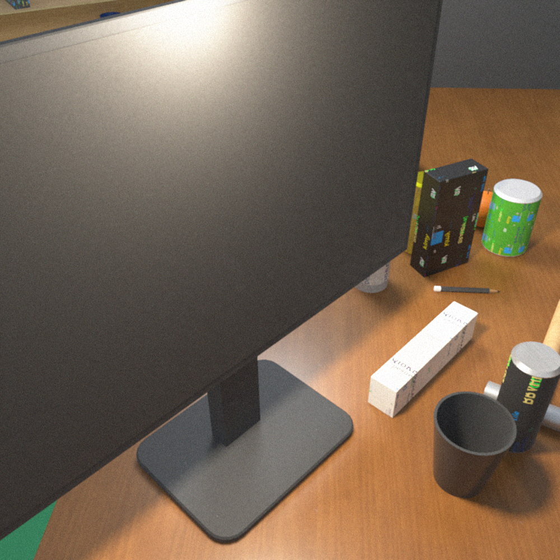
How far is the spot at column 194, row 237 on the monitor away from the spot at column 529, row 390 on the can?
390 mm
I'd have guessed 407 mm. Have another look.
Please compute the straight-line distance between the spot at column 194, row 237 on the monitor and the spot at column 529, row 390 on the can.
390 mm
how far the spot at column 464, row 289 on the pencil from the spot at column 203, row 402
439 mm
